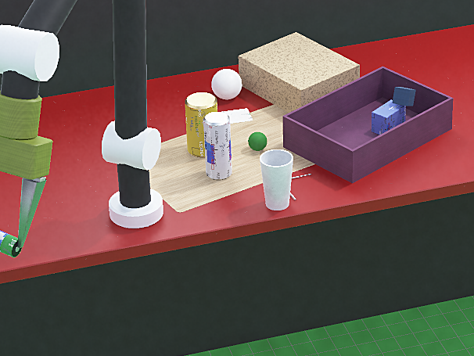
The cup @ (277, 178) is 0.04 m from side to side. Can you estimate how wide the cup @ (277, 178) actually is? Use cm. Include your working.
Physical size ≈ 4.0 cm (your figure)
No estimate is needed, so the answer is 4.0 cm.
